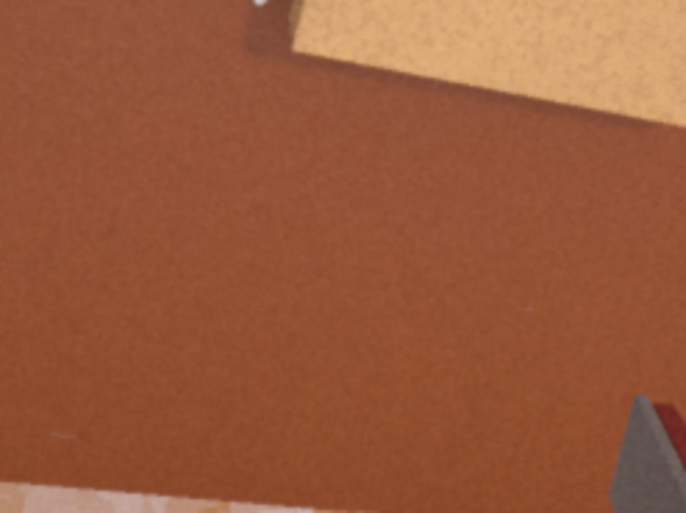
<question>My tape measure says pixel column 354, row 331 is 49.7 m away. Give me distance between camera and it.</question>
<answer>It looks closer to 49.7 centimeters, so I'd double-check that 49.7 m.</answer>
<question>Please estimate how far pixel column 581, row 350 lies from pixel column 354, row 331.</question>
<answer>It comes to 10.4 centimeters.</answer>
